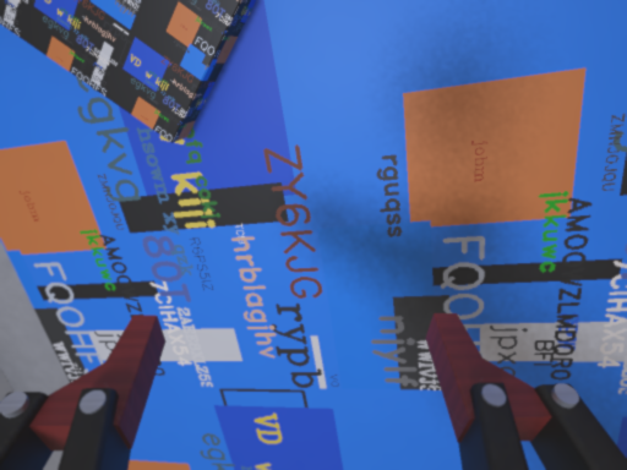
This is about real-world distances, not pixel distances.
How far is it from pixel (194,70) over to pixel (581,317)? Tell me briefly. Straight-line distance, pixel (194,70) to pixel (581,317): 30 cm.
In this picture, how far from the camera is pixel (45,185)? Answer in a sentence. The camera is separated from pixel (45,185) by 30 cm.
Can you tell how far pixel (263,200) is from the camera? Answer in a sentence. The camera sees pixel (263,200) at a depth of 28 cm.
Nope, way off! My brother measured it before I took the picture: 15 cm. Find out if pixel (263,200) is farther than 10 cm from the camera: Yes.
